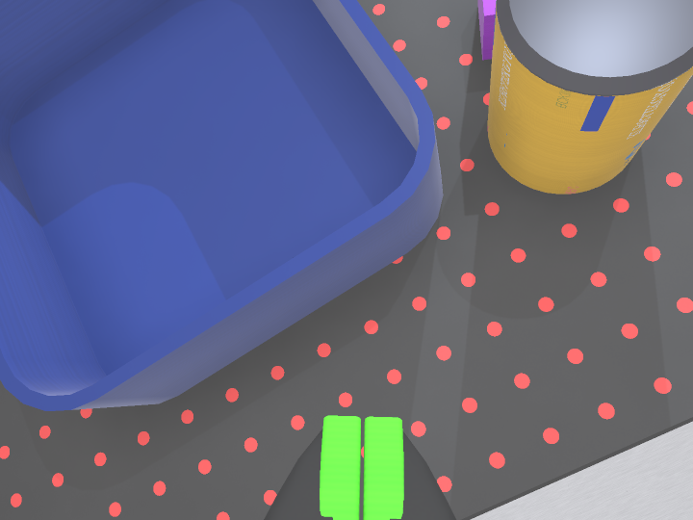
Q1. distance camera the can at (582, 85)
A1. 7.2 inches.

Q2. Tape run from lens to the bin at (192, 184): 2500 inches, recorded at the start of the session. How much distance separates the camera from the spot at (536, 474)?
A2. 10.3 inches.

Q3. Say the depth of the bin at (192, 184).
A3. That 2500 inches doesn't fit this picture. I'd estimate 12.9 inches.

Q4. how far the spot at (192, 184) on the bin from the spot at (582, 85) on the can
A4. 8.6 inches.

